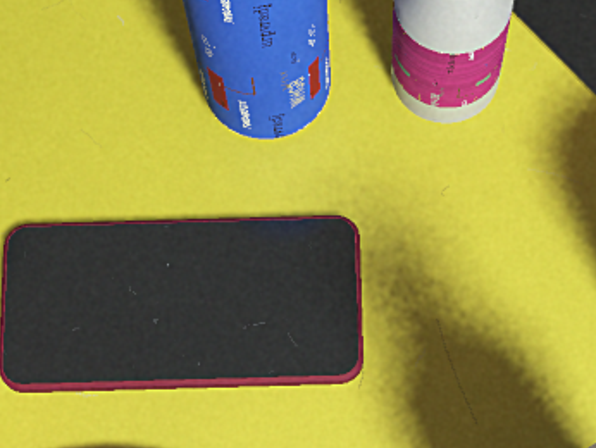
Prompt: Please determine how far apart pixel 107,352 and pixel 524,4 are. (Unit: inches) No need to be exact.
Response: approximately 42 inches

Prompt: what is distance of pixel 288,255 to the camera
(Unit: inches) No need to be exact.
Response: approximately 25 inches

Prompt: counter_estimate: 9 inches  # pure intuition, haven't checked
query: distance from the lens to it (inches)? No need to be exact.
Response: approximately 25 inches

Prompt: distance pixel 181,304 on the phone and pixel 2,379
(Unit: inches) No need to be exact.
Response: approximately 3 inches

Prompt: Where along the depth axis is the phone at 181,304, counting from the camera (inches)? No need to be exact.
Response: approximately 25 inches

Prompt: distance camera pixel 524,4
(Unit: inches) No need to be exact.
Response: approximately 63 inches

